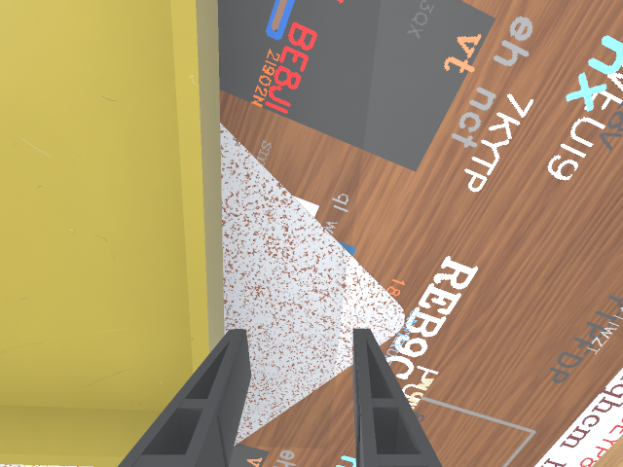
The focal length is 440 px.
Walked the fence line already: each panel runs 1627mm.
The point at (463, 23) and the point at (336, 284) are 111mm apart.
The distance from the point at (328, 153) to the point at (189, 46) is 62mm.
